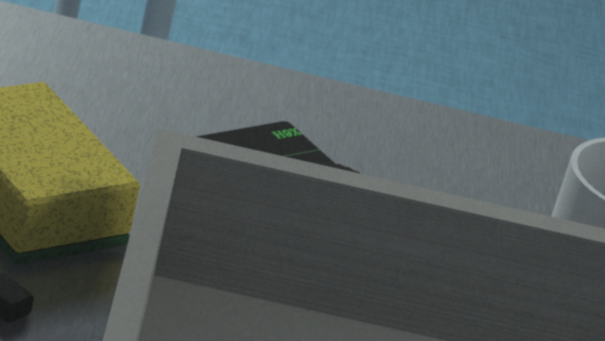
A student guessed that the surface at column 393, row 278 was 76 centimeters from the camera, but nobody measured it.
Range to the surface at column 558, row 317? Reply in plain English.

I'd say 103 centimeters.

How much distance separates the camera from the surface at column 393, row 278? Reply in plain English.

102 centimeters from the camera.

